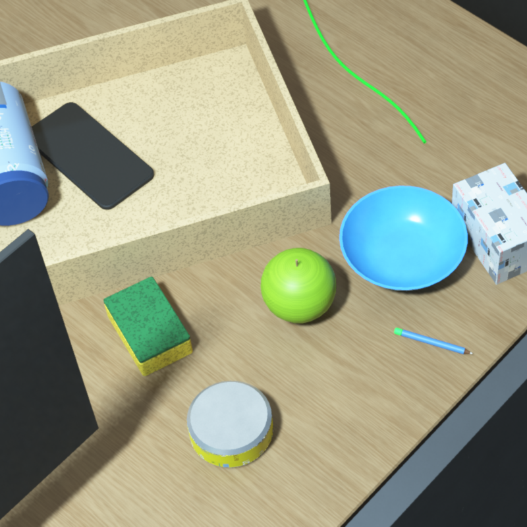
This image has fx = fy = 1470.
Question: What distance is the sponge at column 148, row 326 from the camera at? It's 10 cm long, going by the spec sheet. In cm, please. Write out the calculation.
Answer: True size = 10.0 cm (from the question)
Opposite edges: (126, 287), (170, 363)
Size in the image = sqrt((170 - 126)^2 + (363 - 287)^2) = 88 px
Depth = focal length * true size / size in the image = 1470 * 10.0 / 88 = 167.0 cm
